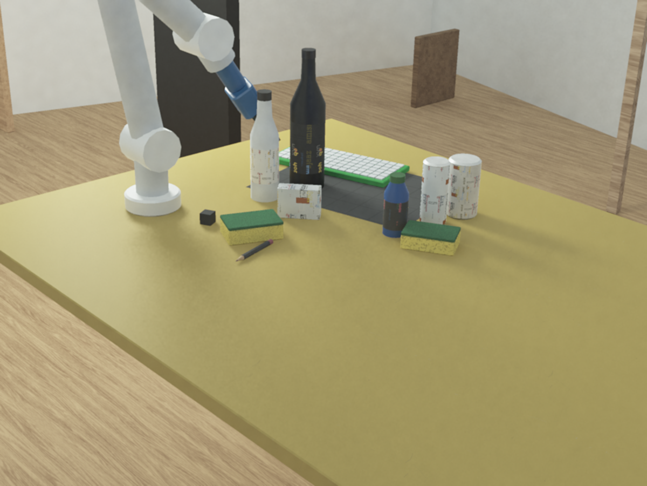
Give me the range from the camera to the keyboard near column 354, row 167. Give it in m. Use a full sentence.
The keyboard near column 354, row 167 sits 2.24 m from the camera.
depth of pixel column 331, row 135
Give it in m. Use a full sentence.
Seen from the camera, pixel column 331, row 135 lies at a depth of 2.5 m.
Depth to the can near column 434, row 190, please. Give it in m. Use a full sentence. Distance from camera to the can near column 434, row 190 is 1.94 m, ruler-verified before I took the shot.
The depth of the can near column 434, row 190 is 1.94 m.
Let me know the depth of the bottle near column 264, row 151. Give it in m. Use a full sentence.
Along the camera's viewing axis, the bottle near column 264, row 151 is 2.03 m out.
